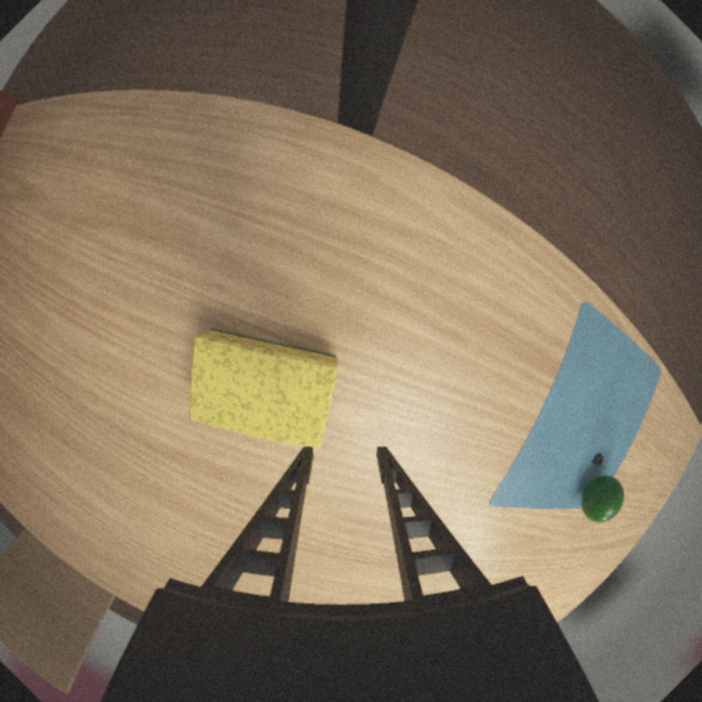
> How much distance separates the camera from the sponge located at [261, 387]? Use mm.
188 mm
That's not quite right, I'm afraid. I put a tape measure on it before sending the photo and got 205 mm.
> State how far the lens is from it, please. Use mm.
205 mm
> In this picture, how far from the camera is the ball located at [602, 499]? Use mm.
254 mm
